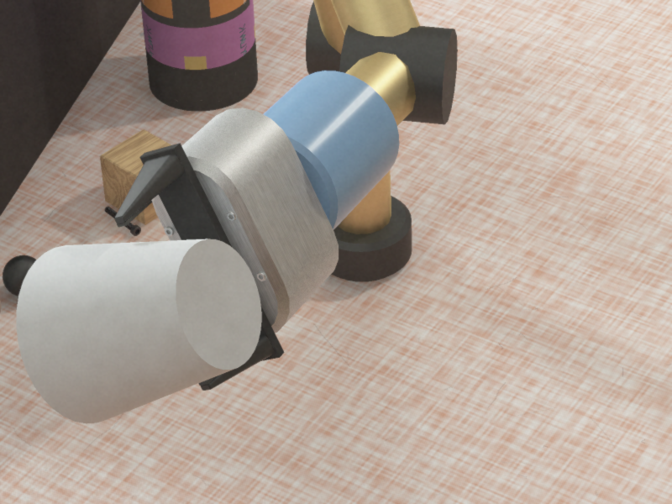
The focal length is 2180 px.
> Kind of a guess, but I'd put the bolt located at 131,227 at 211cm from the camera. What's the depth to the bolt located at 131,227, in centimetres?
approx. 160.3cm
